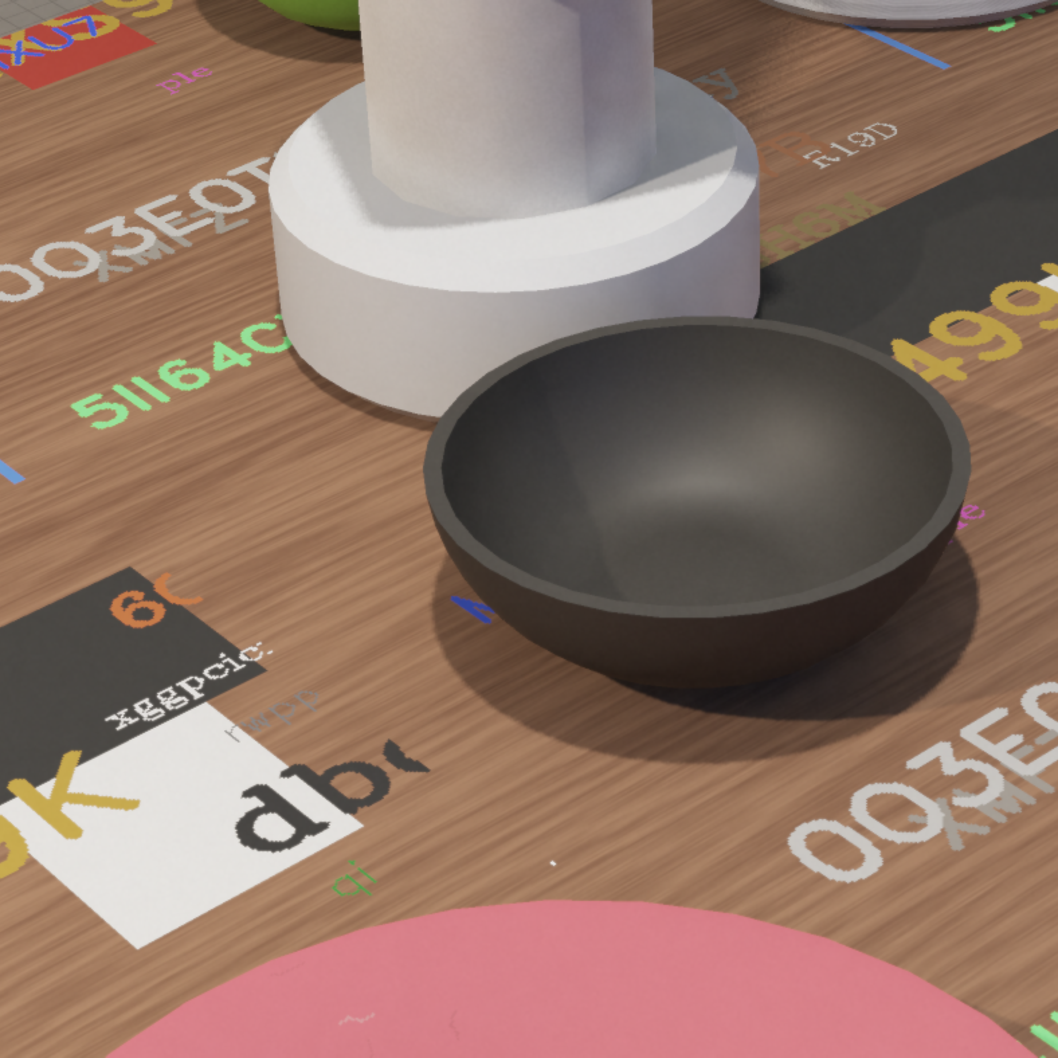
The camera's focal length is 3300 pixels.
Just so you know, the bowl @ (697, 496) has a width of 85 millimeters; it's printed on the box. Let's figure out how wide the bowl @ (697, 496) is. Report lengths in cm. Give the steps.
Real size = 8.5 cm (as stated)
There's nothing to calculate: the width is 8.5 cm.
